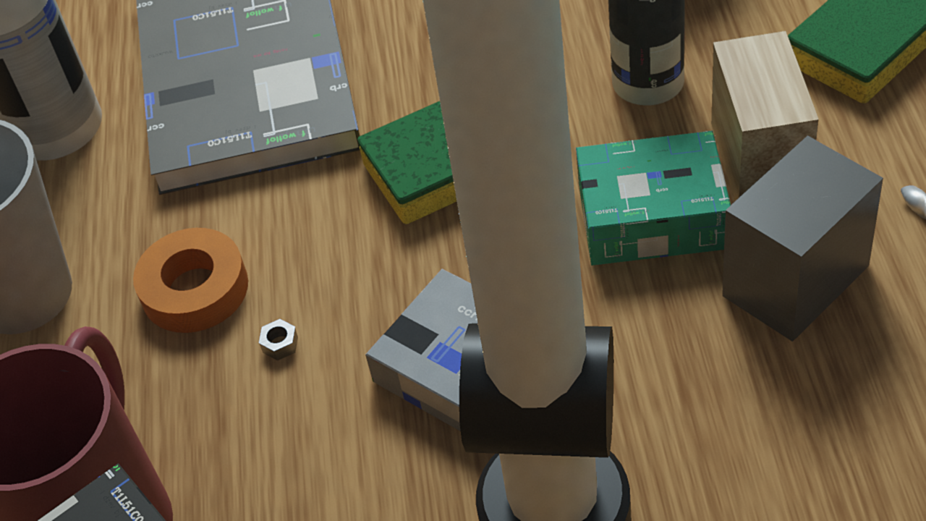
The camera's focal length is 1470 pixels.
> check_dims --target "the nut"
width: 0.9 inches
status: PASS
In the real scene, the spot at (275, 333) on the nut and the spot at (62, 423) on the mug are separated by 5.6 inches, point to point.
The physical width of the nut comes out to 0.9 inches.
